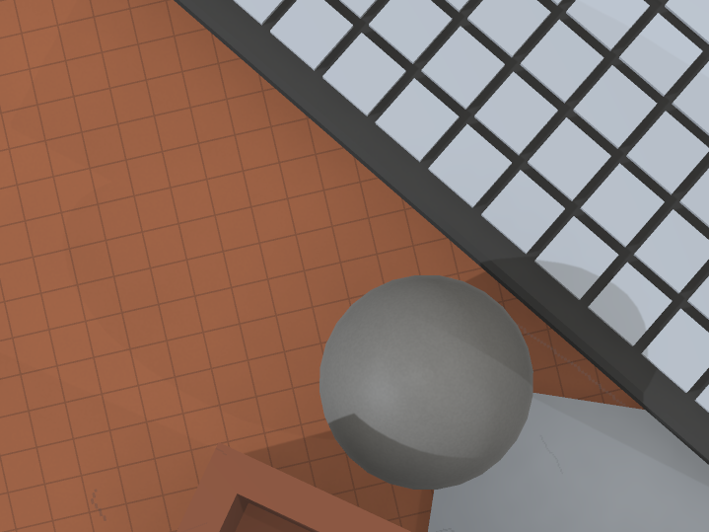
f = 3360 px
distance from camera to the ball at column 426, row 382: 86.1 cm
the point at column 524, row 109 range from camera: 90.8 cm
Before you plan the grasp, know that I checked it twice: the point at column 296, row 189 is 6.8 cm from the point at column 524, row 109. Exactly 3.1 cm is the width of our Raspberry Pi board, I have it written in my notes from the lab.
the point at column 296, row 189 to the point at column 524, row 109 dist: 6.8 cm
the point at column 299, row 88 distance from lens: 91.5 cm
